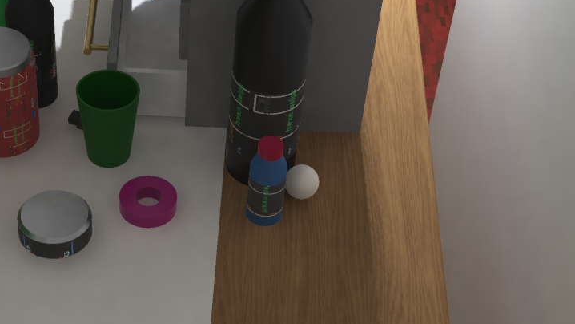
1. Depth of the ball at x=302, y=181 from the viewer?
1.6 metres
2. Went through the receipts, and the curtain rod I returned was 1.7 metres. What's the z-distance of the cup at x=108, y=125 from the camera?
1.5 metres
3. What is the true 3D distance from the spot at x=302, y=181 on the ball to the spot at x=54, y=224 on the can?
0.3 metres
